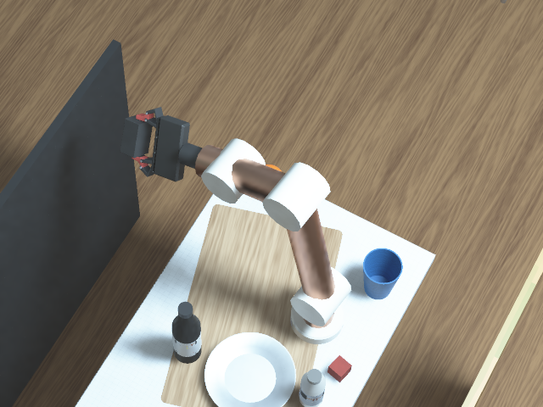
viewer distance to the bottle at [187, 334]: 285 cm.
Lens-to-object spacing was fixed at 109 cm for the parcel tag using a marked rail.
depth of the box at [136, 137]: 287 cm.
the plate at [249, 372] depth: 298 cm.
